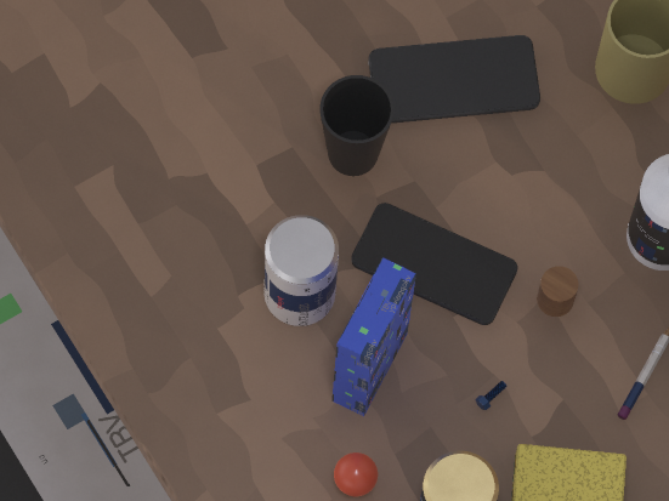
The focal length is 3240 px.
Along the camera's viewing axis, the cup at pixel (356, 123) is 3.05 metres out.
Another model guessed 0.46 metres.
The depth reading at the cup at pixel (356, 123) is 3.05 metres.
